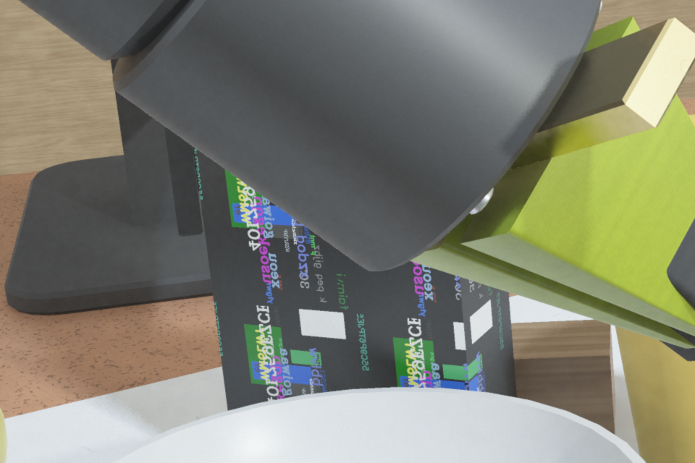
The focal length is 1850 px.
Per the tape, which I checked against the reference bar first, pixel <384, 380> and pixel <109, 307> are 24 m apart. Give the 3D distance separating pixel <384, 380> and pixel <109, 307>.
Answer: It looks closer to 24.2 cm, so I'd double-check that 24 m.
